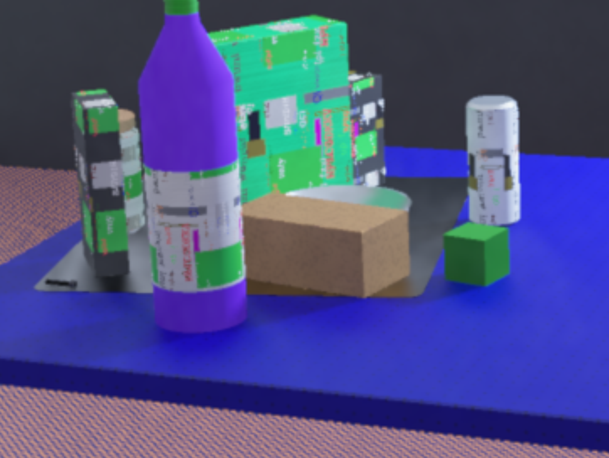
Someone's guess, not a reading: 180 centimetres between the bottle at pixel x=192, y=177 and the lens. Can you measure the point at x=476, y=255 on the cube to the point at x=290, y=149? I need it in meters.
0.32
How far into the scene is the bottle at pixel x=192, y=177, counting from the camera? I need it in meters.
1.96
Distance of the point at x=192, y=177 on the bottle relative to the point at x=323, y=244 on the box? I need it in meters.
0.18
